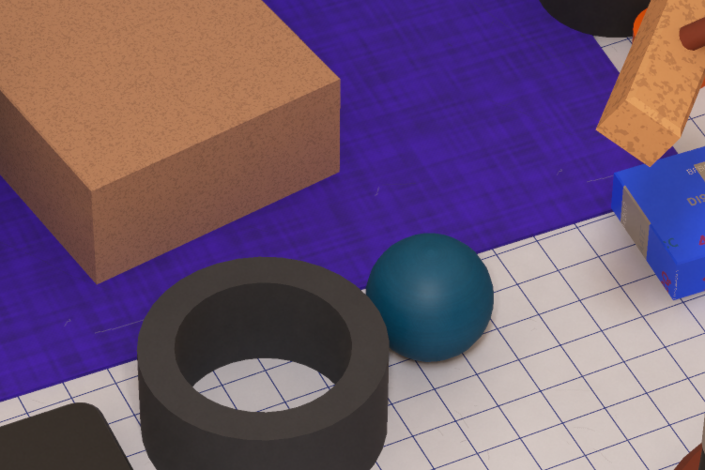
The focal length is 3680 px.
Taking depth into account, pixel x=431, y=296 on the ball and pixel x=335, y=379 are 0.2ft apart.
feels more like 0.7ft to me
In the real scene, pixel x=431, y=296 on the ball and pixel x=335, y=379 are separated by 0.2ft, point to point.
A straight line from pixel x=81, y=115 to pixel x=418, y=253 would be 0.6ft long.
